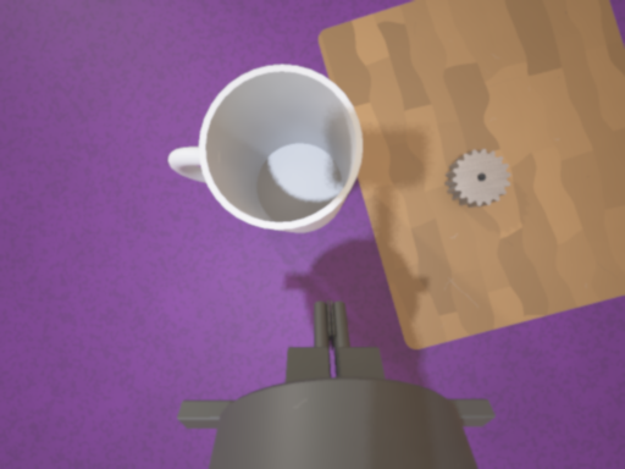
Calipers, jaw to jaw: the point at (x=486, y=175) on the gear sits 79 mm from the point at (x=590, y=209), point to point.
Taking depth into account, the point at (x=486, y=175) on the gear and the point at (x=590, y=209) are 79 mm apart.
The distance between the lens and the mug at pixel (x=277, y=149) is 189 mm.
